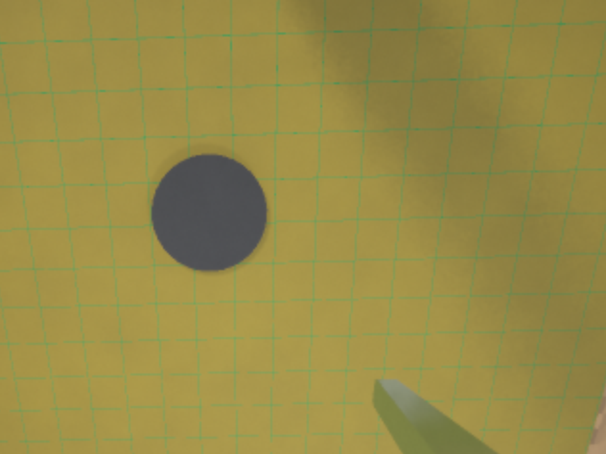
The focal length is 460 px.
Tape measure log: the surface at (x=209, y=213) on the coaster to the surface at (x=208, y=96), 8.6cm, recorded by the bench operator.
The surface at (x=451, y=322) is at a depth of 42.8cm.
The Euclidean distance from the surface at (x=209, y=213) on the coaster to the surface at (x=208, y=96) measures 8.6cm.
